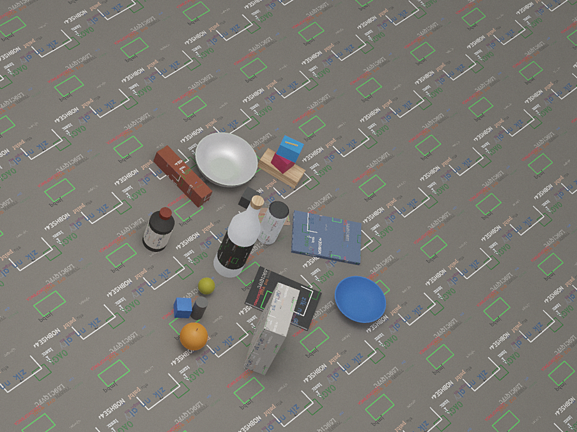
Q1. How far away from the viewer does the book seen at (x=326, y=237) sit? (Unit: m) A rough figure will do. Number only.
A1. 4.4

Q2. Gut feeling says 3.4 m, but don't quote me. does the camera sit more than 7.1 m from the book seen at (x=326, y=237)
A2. No

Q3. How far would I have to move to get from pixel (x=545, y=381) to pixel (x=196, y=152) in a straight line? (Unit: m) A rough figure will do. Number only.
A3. 1.1

